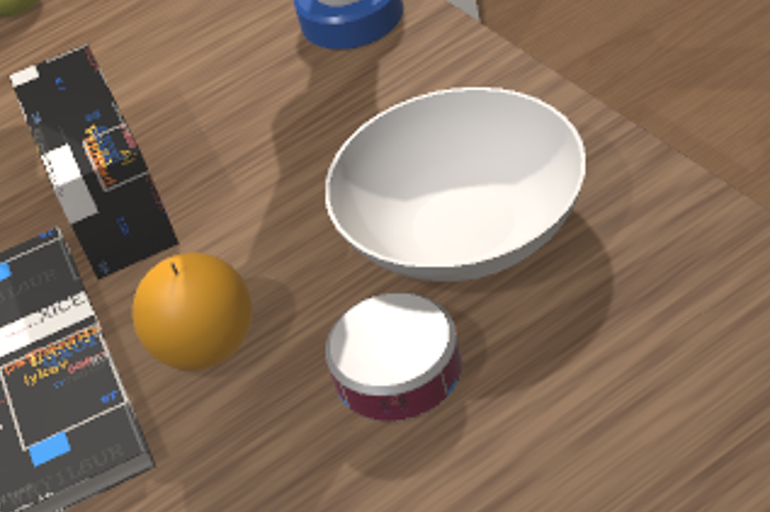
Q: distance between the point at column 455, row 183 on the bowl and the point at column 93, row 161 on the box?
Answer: About 26.3 cm.
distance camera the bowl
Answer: About 98.9 cm.
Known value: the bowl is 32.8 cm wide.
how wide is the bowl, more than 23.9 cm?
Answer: Yes.
